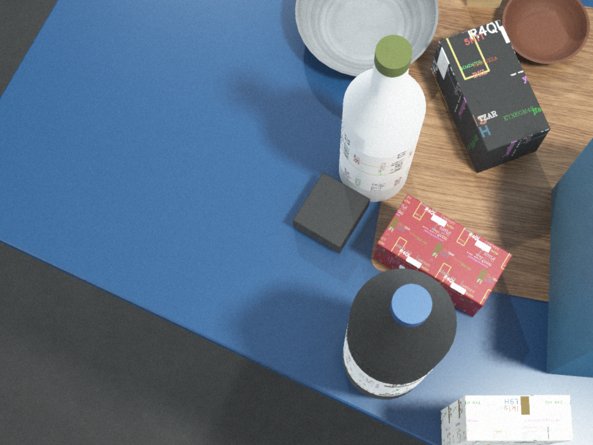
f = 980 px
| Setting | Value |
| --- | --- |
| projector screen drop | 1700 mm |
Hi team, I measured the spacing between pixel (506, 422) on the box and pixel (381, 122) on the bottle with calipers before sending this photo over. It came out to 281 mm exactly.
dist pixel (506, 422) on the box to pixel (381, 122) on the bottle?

281 mm.

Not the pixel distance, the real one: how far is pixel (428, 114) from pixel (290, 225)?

Roughly 199 mm.

